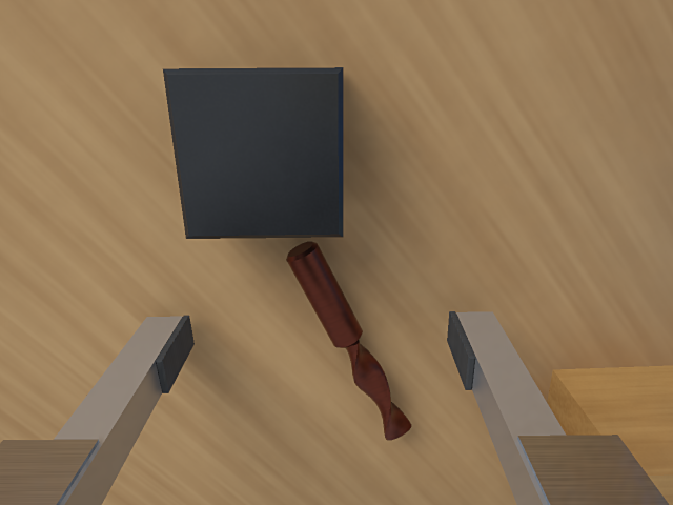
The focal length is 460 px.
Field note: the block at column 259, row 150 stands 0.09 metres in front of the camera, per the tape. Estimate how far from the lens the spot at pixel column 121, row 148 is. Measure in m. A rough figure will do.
0.11 metres.
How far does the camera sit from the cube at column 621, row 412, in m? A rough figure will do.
0.12 metres.
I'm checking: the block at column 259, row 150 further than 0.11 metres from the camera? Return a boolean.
False
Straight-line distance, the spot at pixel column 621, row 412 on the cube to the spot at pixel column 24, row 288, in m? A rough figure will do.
0.16 metres.
